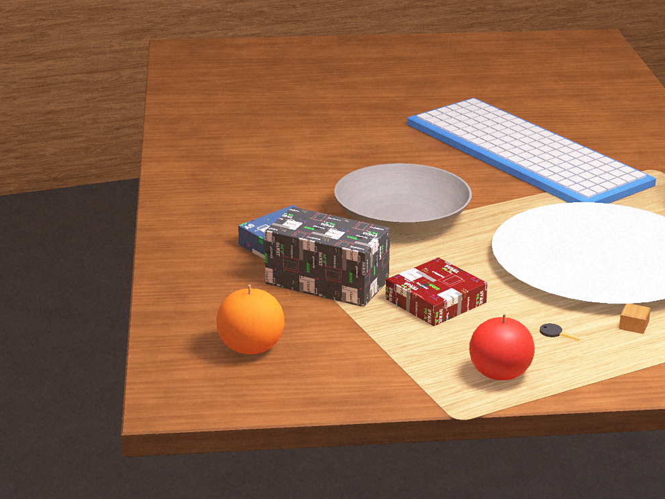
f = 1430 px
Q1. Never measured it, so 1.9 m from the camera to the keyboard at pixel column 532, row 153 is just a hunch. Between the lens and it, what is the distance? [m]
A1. 1.96

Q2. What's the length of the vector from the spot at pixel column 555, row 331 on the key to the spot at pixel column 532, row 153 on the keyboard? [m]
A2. 0.45

